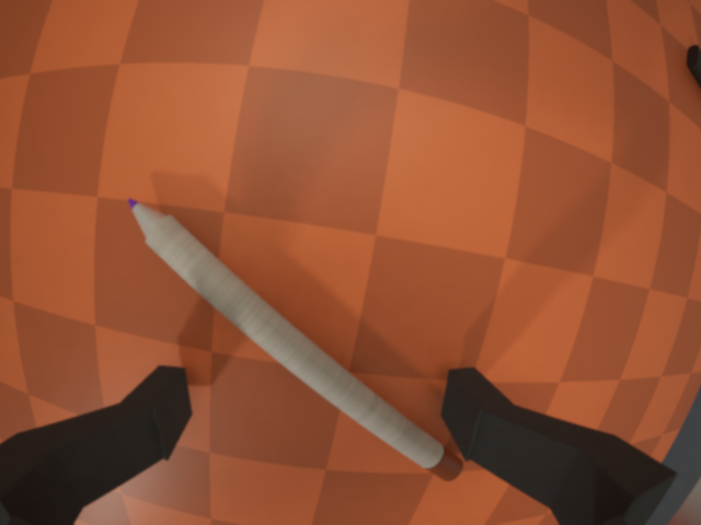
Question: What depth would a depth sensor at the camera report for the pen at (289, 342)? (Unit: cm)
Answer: approx. 9 centimeters

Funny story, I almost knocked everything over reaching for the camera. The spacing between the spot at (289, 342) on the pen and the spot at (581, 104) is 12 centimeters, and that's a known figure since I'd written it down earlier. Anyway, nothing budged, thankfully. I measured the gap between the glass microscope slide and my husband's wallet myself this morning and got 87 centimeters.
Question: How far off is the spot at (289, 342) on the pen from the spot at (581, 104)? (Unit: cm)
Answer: 12 centimeters

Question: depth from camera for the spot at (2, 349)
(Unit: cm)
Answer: approx. 8.6 centimeters

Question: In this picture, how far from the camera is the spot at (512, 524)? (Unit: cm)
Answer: approx. 12.9 centimeters

